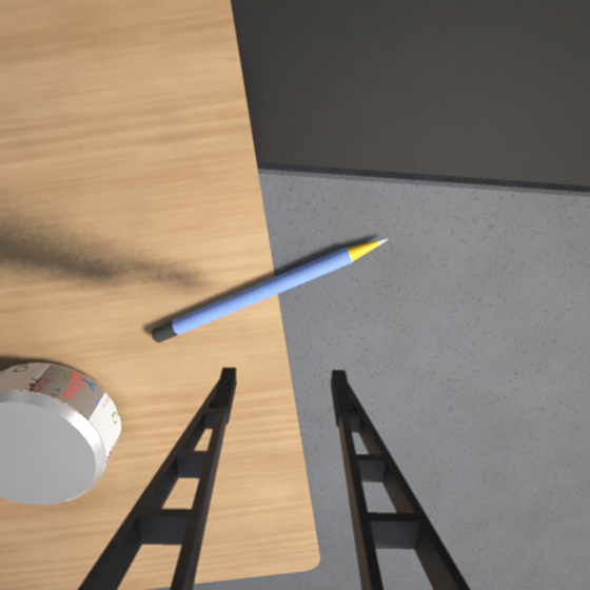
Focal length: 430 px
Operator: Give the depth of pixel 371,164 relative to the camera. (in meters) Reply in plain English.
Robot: Along the camera's viewing axis, pixel 371,164 is 1.003 meters out.
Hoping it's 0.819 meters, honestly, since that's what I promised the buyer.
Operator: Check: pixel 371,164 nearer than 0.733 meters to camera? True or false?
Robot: false
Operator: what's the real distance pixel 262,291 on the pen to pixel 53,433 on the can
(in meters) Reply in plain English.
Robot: The segment joining pixel 262,291 on the pen and pixel 53,433 on the can has a length of 0.139 meters.
